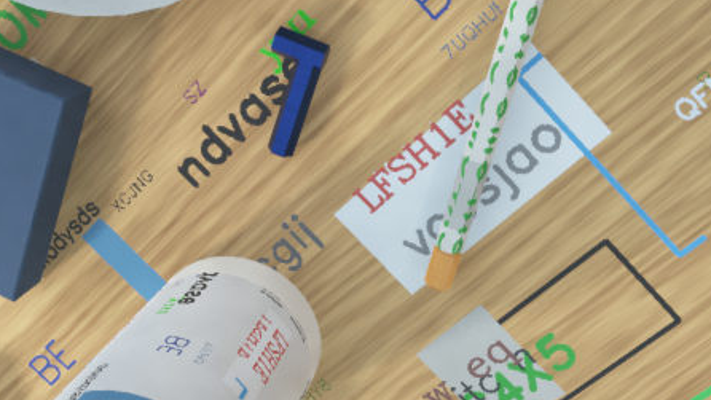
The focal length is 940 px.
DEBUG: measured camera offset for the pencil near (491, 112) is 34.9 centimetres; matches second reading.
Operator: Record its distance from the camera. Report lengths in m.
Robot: 0.349 m
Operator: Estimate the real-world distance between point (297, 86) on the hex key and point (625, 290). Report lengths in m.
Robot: approx. 0.153 m
